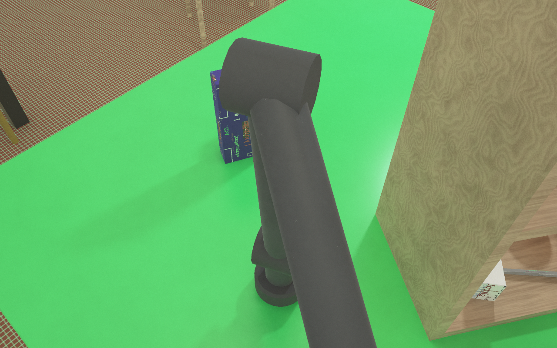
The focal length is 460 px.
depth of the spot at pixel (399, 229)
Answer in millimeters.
681 mm, roughly.
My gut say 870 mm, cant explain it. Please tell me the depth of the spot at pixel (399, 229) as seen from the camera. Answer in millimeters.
Roughly 681 mm from the viewpoint.
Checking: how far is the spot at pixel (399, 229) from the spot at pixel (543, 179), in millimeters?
approx 326 mm
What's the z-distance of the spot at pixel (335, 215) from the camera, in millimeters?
The camera is 323 mm from the spot at pixel (335, 215).
